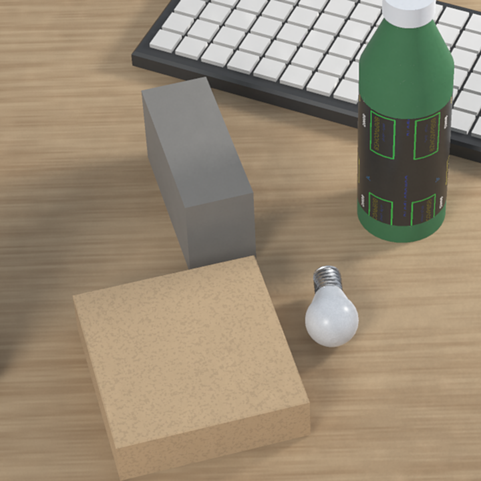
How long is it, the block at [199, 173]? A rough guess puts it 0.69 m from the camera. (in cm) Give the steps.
Depth ≈ 117.1 cm
Endpoints: (167, 85), (231, 260)
Apparent size = √((231 − 167)² + (260 − 85)²) = 186 px
Focal length ≈ 1910 px
Physical size = depth × apparent size ÷ focal length = 117.1 × 186 ÷ 1910 = 11.4 cm
